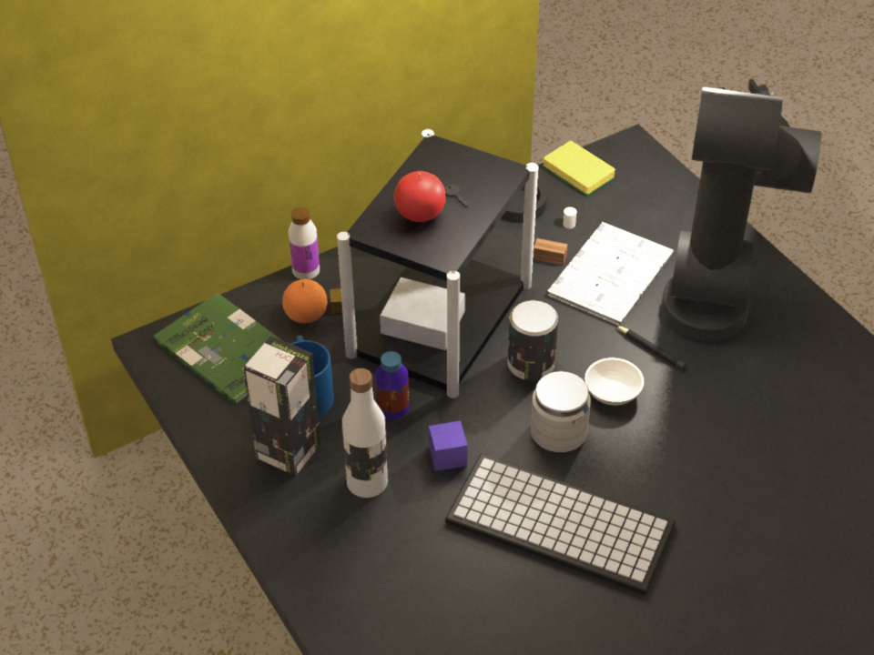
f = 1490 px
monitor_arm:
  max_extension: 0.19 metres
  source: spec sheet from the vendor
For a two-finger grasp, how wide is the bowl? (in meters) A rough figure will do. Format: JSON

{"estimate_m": 0.1}

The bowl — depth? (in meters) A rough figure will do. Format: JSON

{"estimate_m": 2.3}

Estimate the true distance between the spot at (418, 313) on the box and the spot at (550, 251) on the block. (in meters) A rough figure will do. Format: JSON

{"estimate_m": 0.3}

